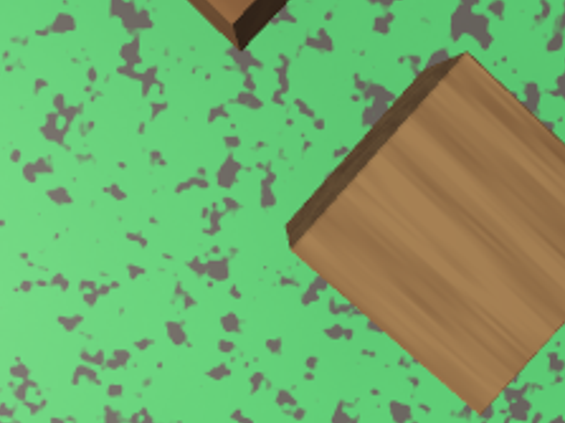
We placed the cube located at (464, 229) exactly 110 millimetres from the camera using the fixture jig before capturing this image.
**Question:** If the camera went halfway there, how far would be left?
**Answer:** That would be 55 millimetres.

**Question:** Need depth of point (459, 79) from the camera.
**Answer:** Depth: 109 millimetres.

